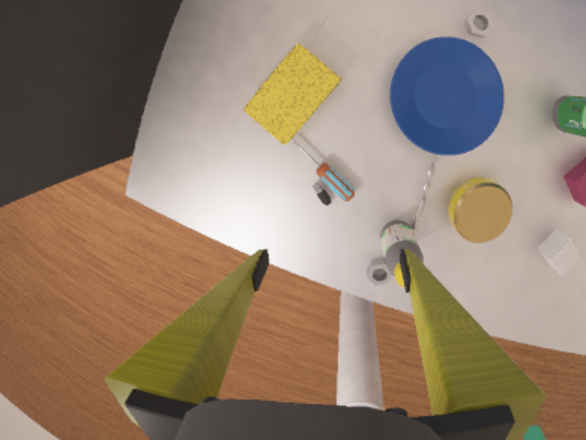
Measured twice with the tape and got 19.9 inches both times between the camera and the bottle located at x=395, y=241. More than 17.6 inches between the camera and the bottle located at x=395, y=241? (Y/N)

Y.

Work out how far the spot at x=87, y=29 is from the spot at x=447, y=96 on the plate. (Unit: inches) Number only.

25

